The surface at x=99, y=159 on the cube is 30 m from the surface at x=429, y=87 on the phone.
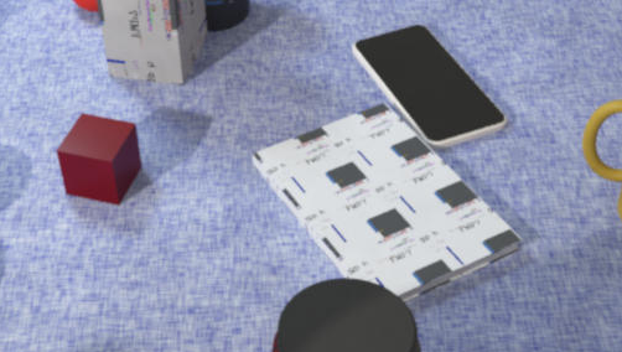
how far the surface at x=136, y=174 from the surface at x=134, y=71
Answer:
About 12.9cm.
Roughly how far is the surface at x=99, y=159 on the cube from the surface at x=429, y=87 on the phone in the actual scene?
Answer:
It looks closer to 30.3cm, so I'd double-check that 30 m.
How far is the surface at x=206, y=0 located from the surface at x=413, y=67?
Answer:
About 20.2cm.
